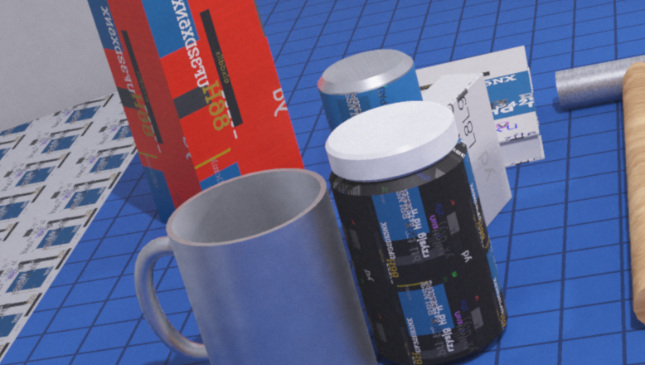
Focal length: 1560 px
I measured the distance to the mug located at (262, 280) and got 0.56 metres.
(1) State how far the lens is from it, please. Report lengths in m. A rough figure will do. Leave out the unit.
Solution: 0.56
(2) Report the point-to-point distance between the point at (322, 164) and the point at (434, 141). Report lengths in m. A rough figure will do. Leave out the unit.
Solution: 0.26
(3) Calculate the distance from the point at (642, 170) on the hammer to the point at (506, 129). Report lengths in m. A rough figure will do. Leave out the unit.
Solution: 0.11
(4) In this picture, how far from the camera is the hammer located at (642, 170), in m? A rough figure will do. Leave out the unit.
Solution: 0.67
